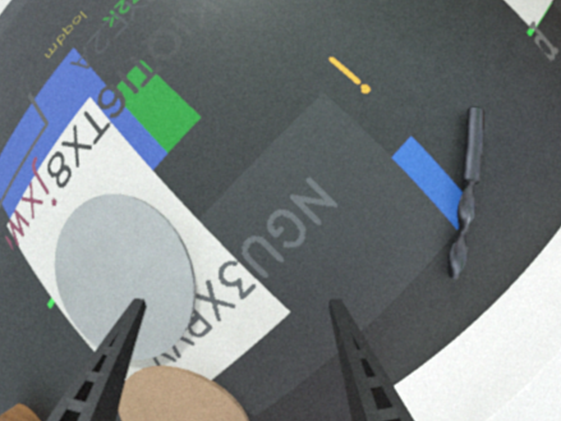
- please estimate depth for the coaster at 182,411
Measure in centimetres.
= 16
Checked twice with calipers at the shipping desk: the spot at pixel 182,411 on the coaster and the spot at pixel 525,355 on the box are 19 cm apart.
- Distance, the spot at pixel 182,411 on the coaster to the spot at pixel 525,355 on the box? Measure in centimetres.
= 19
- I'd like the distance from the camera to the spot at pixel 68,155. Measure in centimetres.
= 16.5
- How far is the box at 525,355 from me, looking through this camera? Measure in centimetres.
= 10
